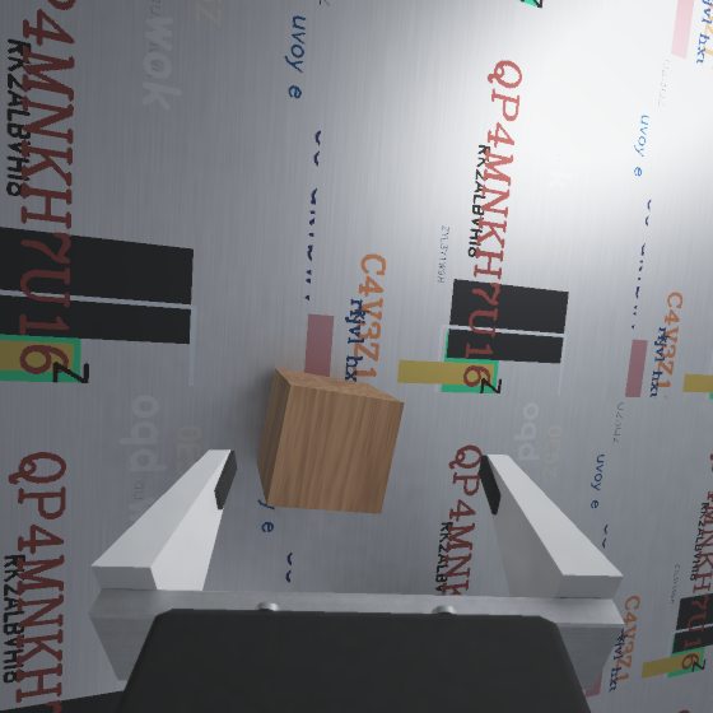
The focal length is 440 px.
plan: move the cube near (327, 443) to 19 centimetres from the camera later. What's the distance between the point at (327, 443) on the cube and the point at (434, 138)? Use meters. Straight line: 0.205 metres.
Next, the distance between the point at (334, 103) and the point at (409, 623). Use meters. ~0.271 metres
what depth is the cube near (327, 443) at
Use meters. Around 0.219 metres.
